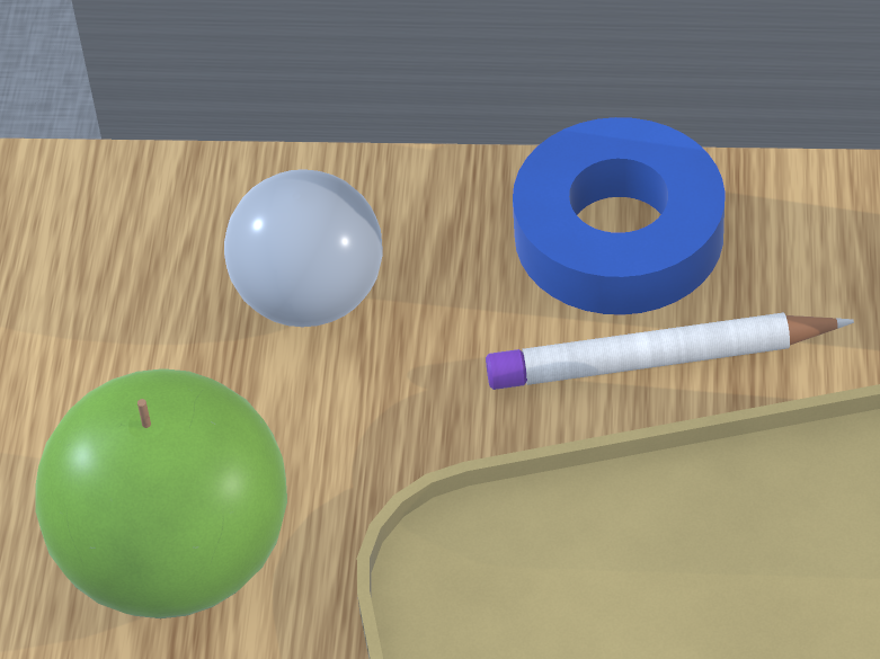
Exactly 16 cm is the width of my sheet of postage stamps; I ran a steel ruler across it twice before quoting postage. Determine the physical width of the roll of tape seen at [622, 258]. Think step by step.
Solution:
Depth ~ 89.7 cm
Edge pixels: (513, 212), (724, 219)
Span in pixels = sqrt((724 - 513)**2 + (219 - 212)**2) = 211 px
Focal length ~ 2800 px
Physical span = depth * span in pixels / focal length = 89.7 * 211 / 2800 = 6.8 cm
